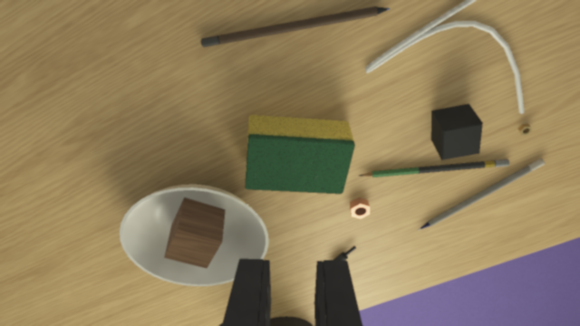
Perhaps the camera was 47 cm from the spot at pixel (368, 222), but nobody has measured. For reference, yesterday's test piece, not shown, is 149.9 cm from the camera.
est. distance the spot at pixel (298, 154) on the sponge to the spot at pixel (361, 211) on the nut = 12.9 cm
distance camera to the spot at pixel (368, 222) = 47.9 cm
